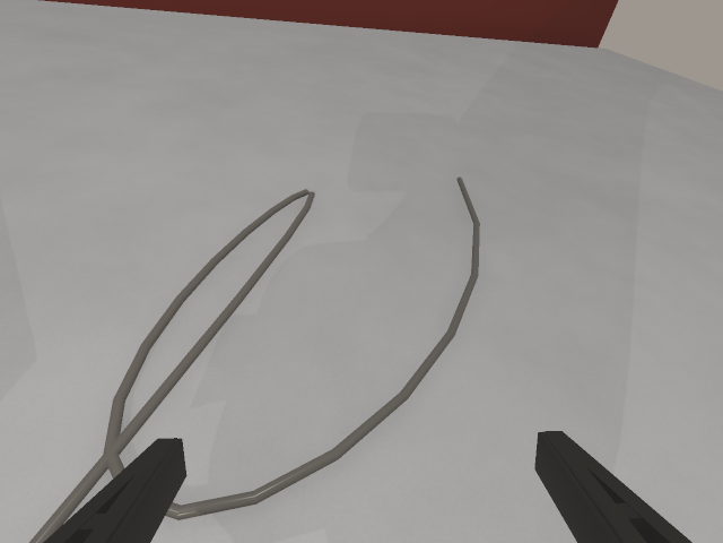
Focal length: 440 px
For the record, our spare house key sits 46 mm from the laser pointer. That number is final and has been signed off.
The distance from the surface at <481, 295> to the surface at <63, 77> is 305 mm.
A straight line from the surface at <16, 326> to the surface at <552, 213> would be 241 mm long.
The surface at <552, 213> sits 242 mm from the camera.
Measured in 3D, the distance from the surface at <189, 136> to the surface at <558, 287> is 210 mm.
